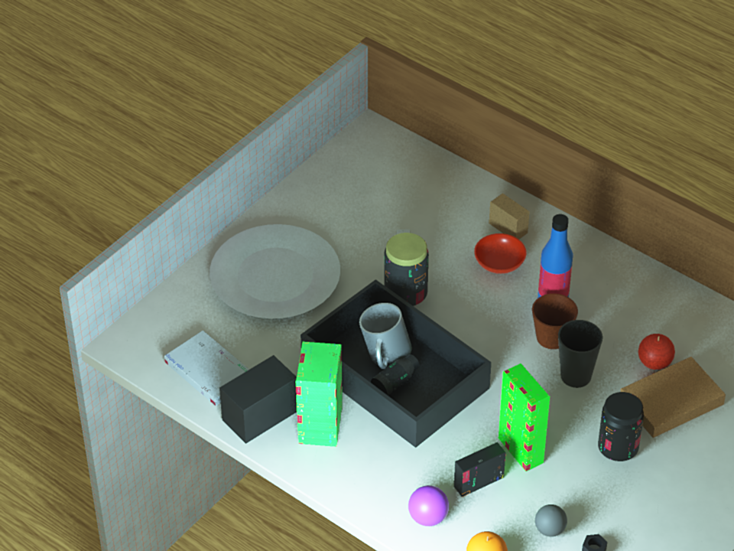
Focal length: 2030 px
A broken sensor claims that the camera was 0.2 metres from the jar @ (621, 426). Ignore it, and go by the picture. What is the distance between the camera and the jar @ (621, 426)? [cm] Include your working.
Actual size ≈ 13.1 cm
Endpoints: (616, 461), (625, 392)
Apparent size = sqrt((625 - 616)^2 + (461 - 392)^2) = 70 px
Distance from the camera = focal length * actual size / apparent size = 2030 * 13.1 / 70 = 379.9 cm
